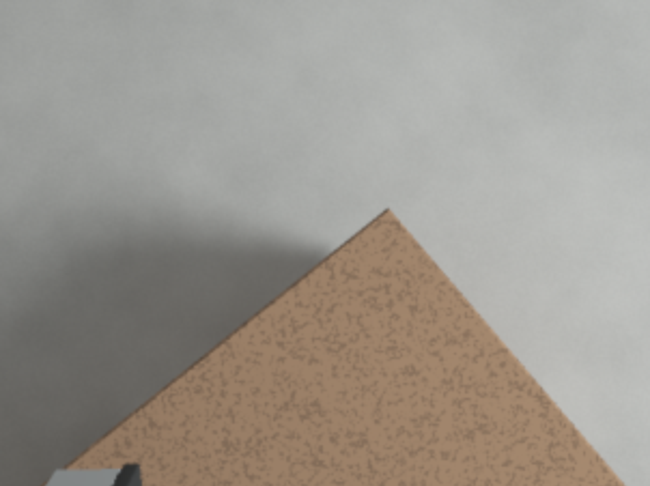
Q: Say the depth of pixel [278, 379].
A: 19.8 centimetres
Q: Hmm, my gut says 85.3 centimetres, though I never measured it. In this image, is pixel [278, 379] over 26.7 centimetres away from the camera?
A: nope
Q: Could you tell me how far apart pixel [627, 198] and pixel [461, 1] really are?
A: 7.5 centimetres
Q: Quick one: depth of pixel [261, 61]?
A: 27.4 centimetres
